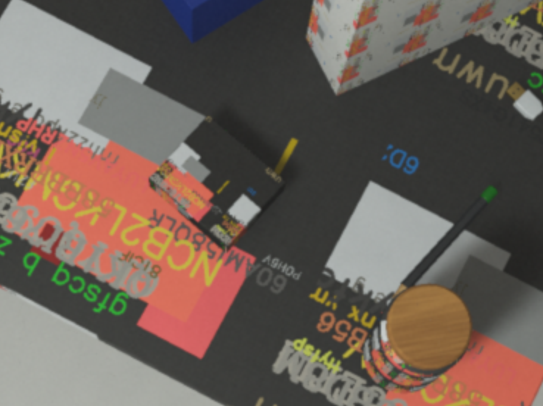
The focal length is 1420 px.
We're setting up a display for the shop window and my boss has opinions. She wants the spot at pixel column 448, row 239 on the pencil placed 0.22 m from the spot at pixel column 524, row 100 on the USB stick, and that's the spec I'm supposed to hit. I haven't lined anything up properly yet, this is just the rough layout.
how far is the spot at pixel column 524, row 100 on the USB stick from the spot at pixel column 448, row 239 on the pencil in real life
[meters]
0.134 m
